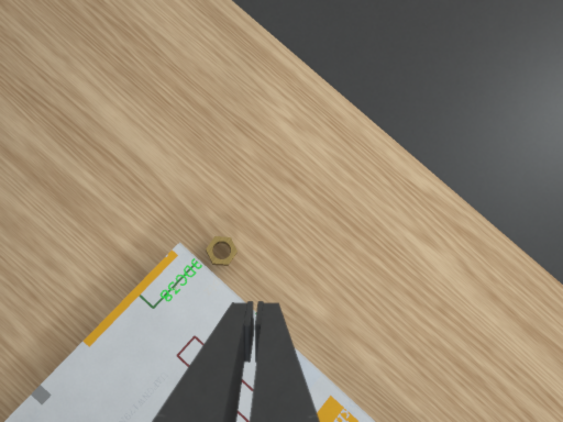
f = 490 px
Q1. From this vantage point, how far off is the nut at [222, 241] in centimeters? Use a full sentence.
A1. The distance from the camera to the nut at [222, 241] is 23cm.

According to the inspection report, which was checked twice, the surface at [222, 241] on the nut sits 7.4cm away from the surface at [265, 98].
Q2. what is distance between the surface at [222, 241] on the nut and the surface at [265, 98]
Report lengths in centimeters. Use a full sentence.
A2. The direct distance between the surface at [222, 241] on the nut and the surface at [265, 98] works out to 7.4cm.

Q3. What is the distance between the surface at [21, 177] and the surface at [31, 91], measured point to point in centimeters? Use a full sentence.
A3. A straight line from the surface at [21, 177] to the surface at [31, 91] would be 4cm long.

